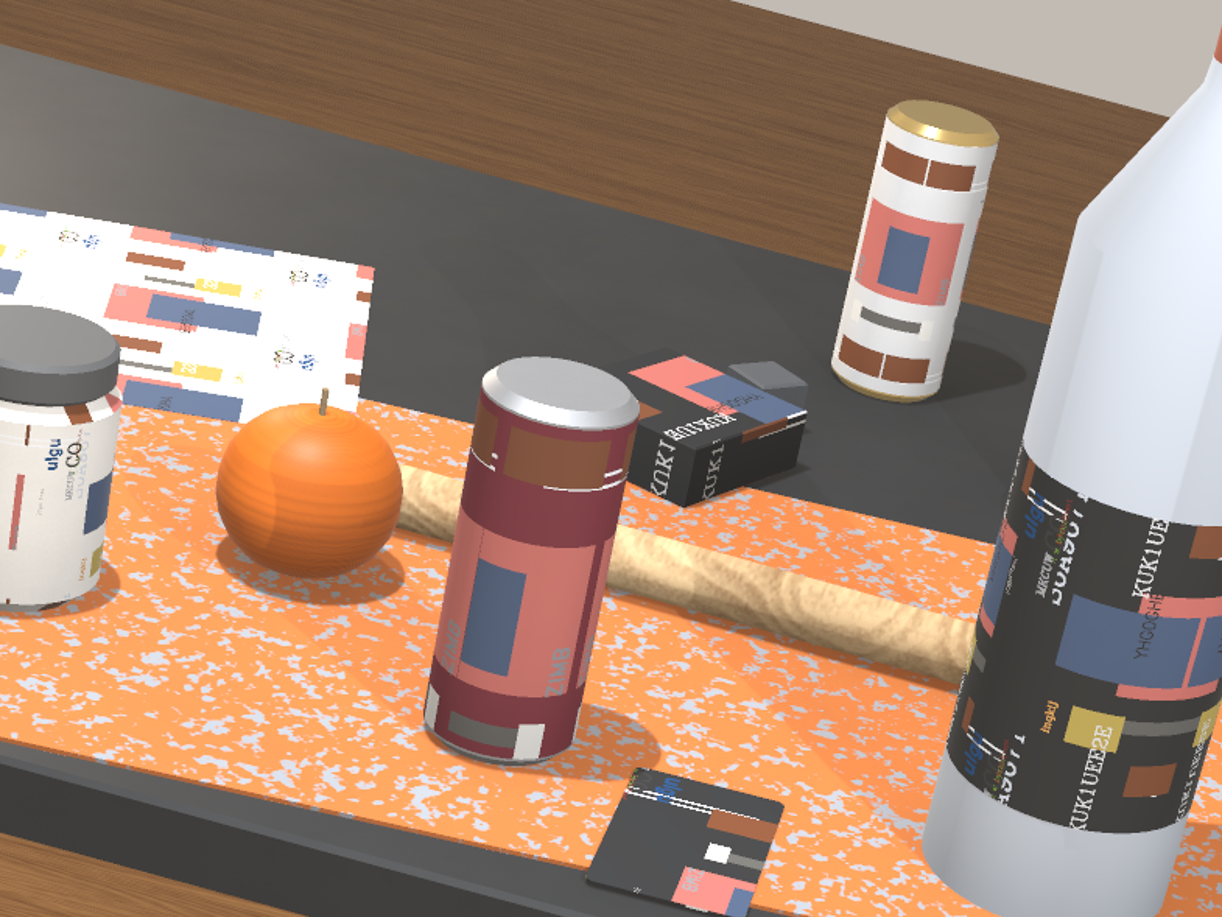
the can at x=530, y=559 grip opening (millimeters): 52
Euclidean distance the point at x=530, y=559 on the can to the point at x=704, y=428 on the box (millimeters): 291
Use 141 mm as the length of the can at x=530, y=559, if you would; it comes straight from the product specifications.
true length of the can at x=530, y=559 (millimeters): 141
